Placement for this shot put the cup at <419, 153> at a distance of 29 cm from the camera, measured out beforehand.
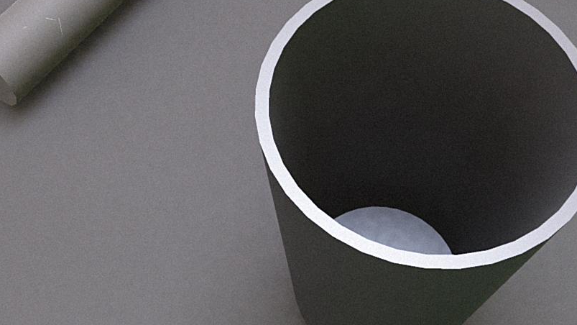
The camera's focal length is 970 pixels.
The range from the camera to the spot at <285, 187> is 21 cm.
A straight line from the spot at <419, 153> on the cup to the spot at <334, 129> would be 3 cm long.
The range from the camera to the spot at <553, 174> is 23 cm.
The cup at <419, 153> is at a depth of 29 cm.
